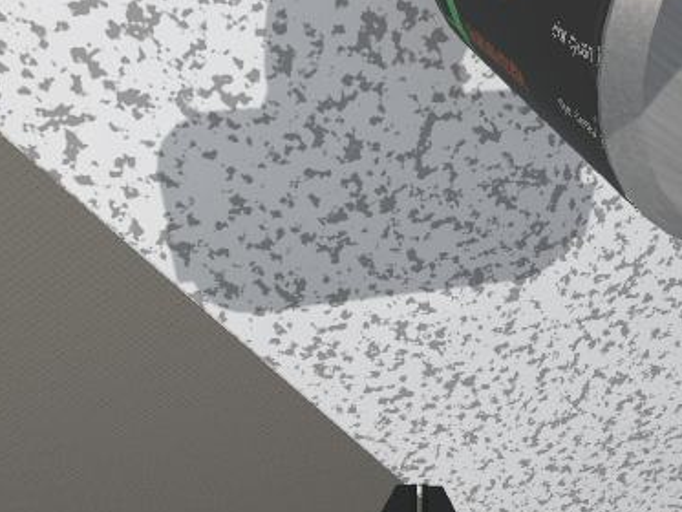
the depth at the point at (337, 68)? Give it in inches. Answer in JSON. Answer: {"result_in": 7.5}
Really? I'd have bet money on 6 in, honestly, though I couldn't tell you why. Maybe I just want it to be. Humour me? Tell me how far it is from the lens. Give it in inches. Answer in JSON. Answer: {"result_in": 7.5}
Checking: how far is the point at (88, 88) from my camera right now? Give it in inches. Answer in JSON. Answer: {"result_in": 7.3}
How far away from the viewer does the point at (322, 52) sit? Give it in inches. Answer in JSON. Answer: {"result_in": 7.3}
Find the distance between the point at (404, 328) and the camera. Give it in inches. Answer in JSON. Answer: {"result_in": 9.6}
